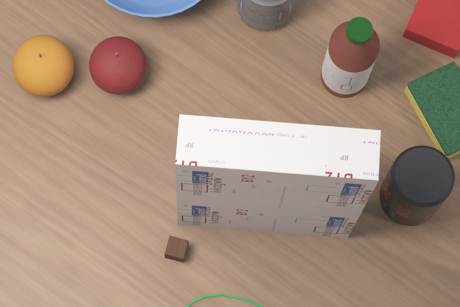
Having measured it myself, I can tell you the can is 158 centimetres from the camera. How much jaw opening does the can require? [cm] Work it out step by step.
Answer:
Distance from the camera = 158.0 cm, as given
Edge pixels: (389, 169), (443, 202)
Apparent span = √((443 − 389)² + (202 − 169)²) = 63 px
Focal length ≈ 1380 px
Physical span = distance from the camera × apparent span / focal length = 158.0 × 63 / 1380 = 7.2 cm
